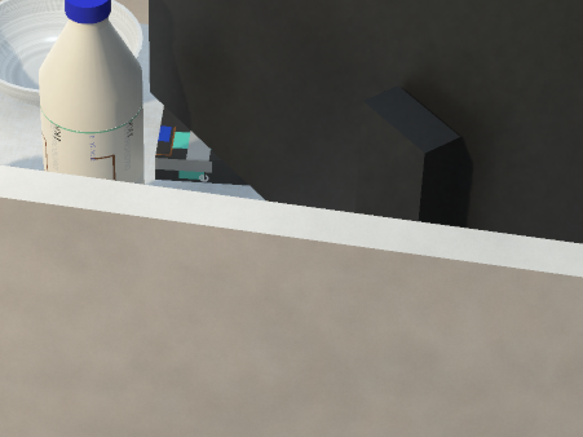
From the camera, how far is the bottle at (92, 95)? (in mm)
1398 millimetres
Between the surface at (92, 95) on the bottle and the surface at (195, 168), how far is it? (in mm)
184 millimetres
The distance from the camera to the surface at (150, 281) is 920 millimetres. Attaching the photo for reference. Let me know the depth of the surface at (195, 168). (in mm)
1575 millimetres
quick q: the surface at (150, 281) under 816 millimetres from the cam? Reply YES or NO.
NO
